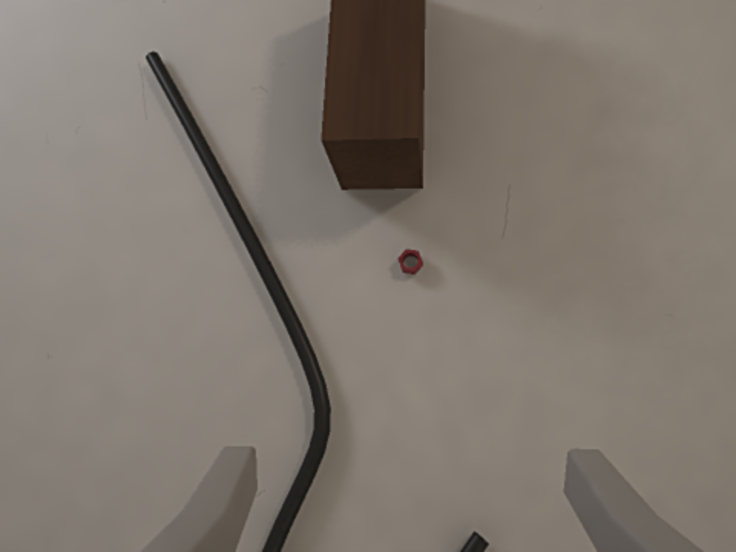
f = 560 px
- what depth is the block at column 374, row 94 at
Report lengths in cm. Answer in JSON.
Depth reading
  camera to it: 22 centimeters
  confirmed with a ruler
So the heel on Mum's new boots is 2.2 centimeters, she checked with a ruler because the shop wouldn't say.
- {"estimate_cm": 22}
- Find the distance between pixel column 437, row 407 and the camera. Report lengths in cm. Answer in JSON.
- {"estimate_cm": 22.7}
